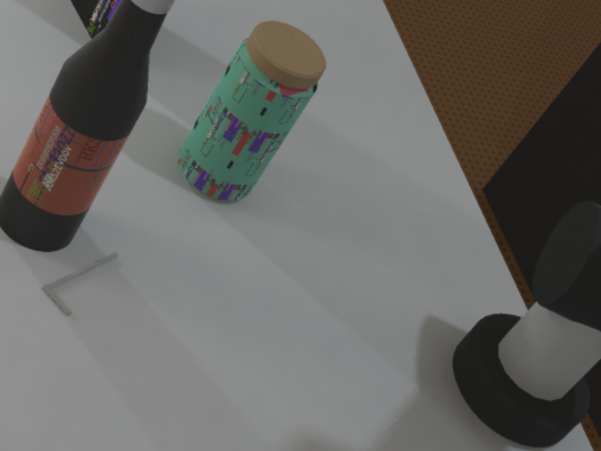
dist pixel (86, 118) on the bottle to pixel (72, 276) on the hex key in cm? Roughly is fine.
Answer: approximately 13 centimetres
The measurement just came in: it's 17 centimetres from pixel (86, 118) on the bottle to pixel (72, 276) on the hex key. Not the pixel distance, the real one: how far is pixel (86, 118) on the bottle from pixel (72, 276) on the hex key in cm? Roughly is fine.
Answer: 17 centimetres
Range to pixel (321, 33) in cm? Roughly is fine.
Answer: approximately 172 centimetres
